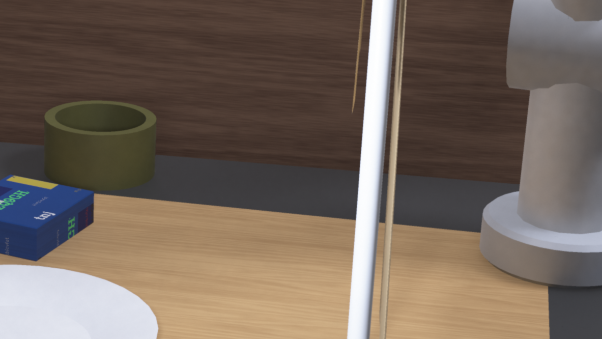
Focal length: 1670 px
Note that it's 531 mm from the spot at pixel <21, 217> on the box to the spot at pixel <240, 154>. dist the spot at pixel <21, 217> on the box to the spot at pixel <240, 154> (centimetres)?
53.1 cm

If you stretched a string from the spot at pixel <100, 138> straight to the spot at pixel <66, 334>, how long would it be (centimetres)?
28.5 cm

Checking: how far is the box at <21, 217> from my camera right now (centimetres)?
122.9 cm

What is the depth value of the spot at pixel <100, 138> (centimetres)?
135.2 cm

